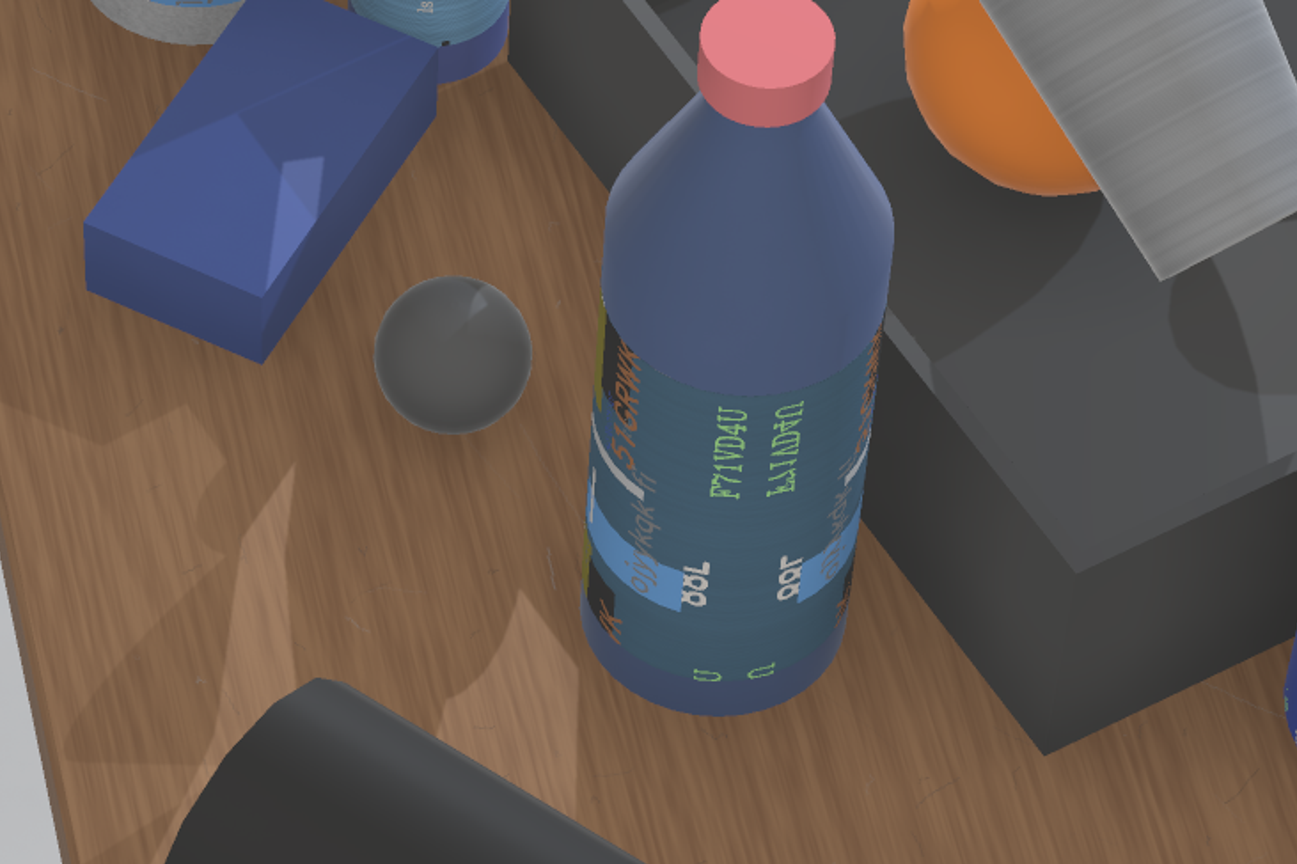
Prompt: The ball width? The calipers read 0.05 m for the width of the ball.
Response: 0.05 m.

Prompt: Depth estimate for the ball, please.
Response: 1.97 m.

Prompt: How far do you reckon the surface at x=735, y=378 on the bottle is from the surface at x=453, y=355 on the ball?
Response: 0.18 m.

